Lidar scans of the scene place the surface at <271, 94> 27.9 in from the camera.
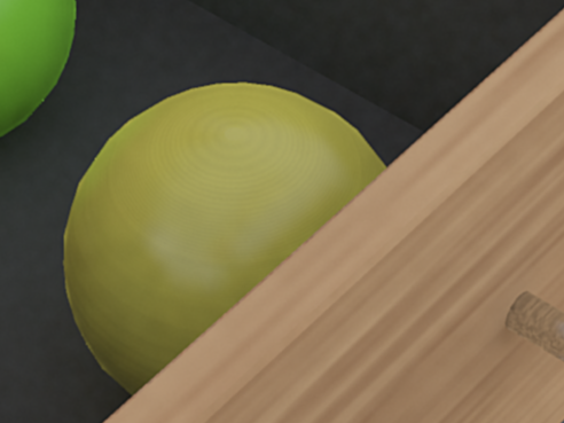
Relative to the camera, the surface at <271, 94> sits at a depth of 27.9 in.
